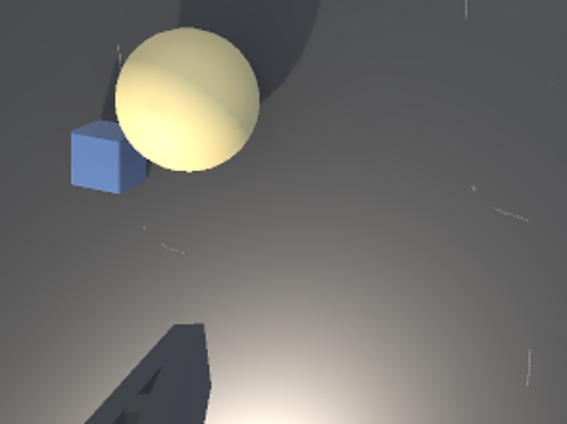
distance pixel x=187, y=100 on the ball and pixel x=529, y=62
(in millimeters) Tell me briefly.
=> Straight-line distance, pixel x=187, y=100 on the ball to pixel x=529, y=62: 129mm.
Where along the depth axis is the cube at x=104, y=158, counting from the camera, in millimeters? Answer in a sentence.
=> The camera depth at the cube at x=104, y=158 is 398mm.
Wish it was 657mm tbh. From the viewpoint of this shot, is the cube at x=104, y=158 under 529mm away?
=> Yes
